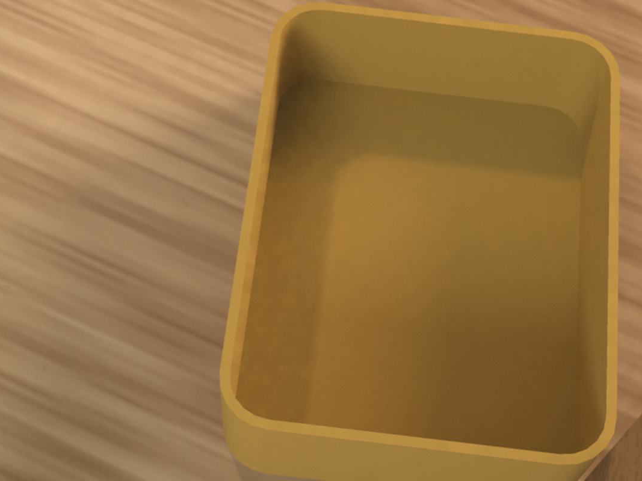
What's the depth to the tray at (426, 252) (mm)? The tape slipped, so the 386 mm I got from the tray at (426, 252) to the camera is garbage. 342 mm
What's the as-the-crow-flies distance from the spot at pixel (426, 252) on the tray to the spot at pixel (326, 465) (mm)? 68 mm
